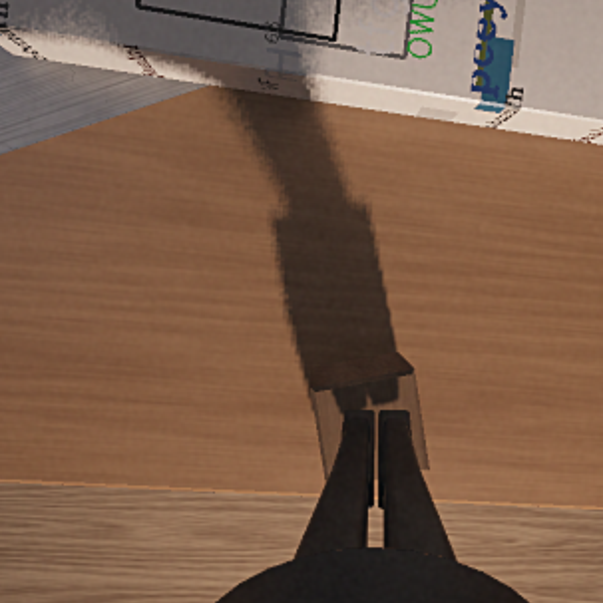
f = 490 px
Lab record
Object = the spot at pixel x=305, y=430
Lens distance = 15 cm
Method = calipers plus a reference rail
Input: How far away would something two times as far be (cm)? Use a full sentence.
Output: That would be 30 cm.
